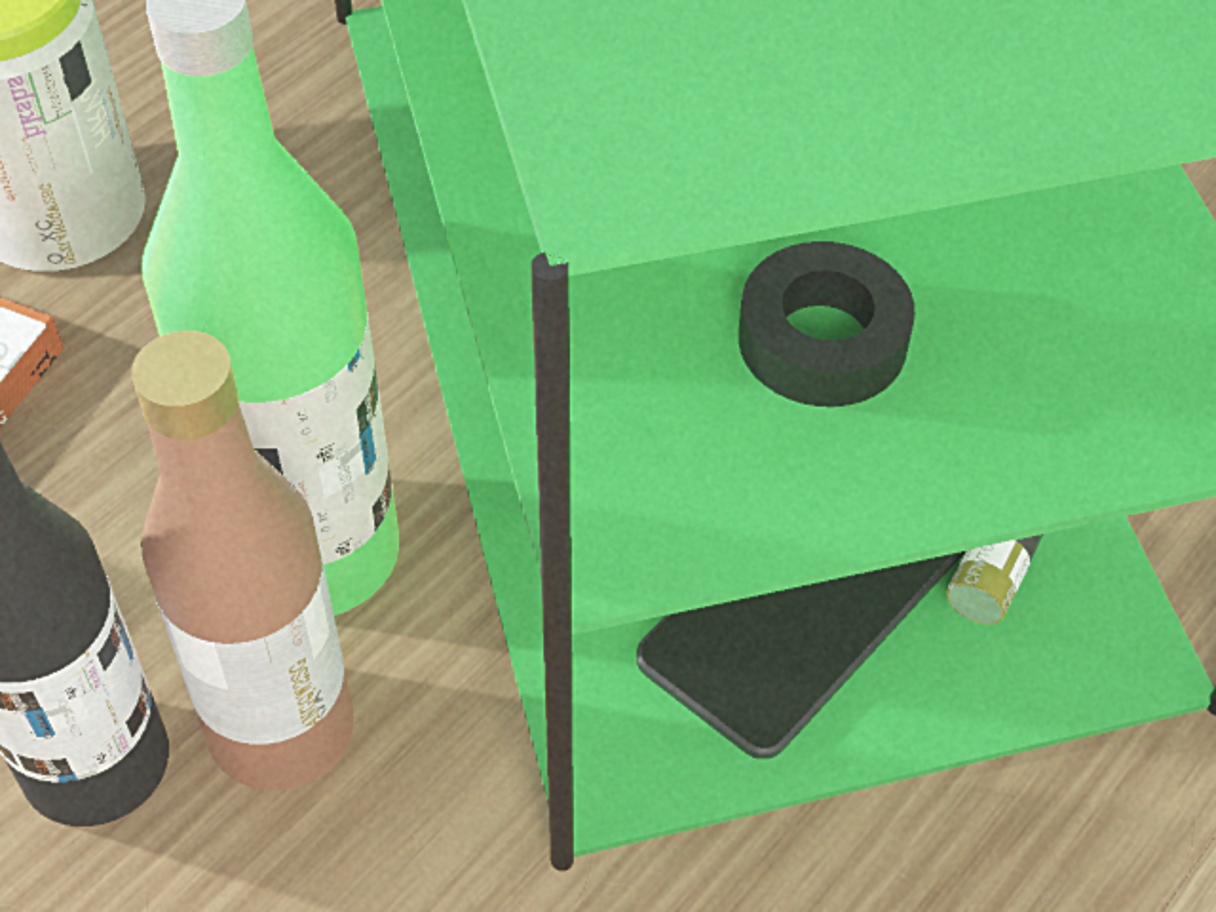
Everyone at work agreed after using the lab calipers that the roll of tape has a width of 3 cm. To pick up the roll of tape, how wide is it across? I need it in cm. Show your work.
Actual span: about 3.0 cm (given)
So the width is 3.0 cm.
